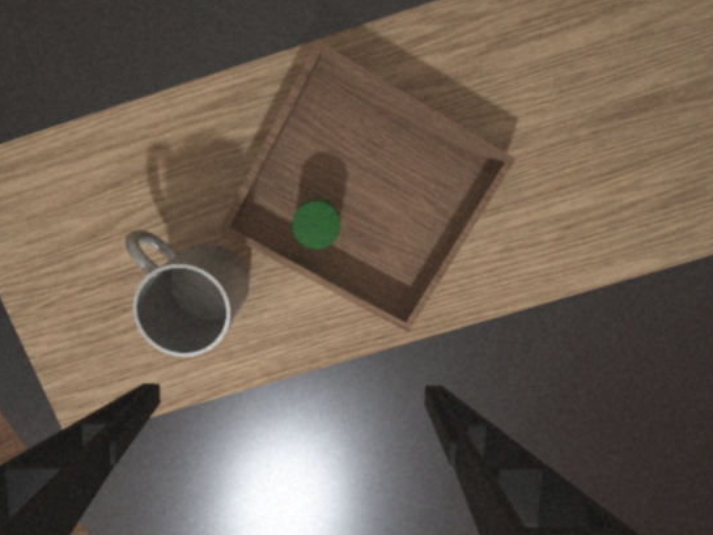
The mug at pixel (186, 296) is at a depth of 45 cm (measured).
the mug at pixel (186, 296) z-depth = 45 cm.
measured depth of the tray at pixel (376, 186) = 43.4 cm.
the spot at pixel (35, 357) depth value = 46.3 cm.
